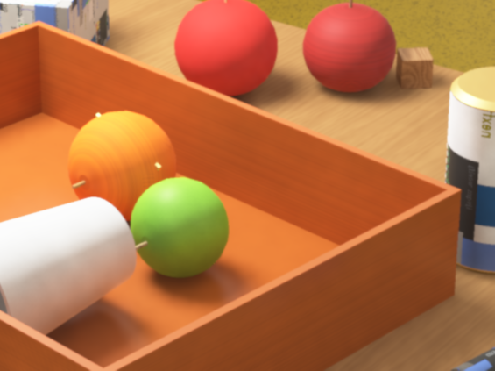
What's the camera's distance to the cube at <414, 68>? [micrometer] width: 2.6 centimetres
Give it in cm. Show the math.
True size = 2.6 cm (your figure)
Edges: (396, 68), (432, 68)
Size in the image = 432 - 396 = 36 px
Focal length: about 1880 px
Depth = focal length * true size / size in the image = 1880 * 2.6 / 36 = 135.8 cm
